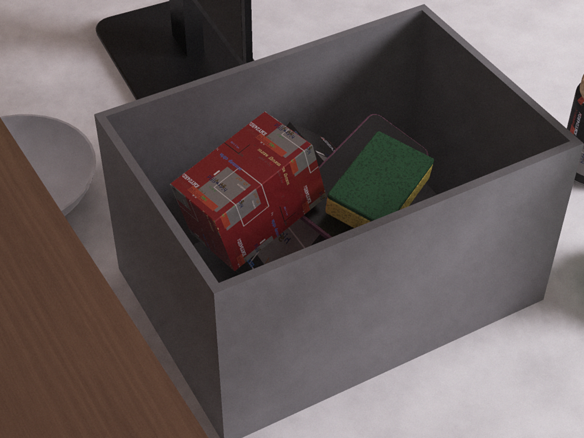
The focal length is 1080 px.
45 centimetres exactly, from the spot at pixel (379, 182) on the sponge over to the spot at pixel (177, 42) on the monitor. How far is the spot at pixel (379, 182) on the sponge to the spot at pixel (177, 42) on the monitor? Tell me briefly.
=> I get 45 centimetres.
